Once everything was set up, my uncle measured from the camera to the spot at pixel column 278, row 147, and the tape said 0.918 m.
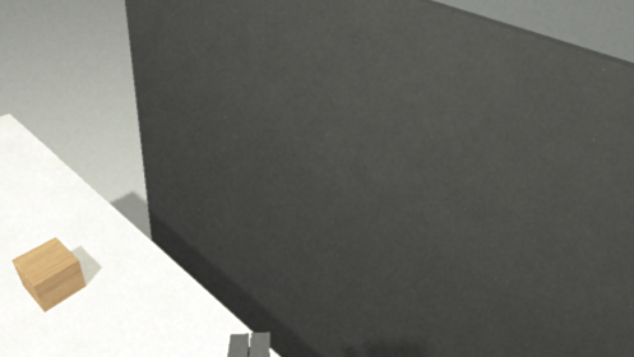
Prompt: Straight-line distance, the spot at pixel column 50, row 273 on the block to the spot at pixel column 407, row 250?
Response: The direct distance between the spot at pixel column 50, row 273 on the block and the spot at pixel column 407, row 250 works out to 0.61 m.

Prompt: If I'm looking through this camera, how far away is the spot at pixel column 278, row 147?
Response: The depth of the spot at pixel column 278, row 147 is 0.918 m.

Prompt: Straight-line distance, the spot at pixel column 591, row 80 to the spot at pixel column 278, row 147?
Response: Going straight from the spot at pixel column 591, row 80 to the spot at pixel column 278, row 147 covers 0.569 m.

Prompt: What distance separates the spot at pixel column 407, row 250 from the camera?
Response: The spot at pixel column 407, row 250 has a depth from the camera of 0.824 m.

